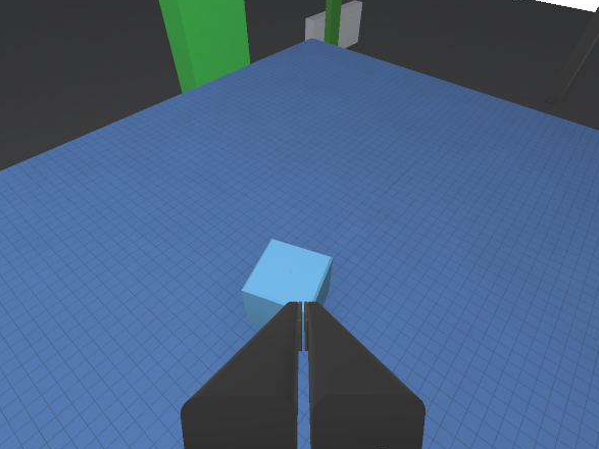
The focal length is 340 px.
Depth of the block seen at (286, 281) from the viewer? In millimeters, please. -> That's 207 millimeters.
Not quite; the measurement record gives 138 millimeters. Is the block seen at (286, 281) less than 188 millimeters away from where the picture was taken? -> Yes
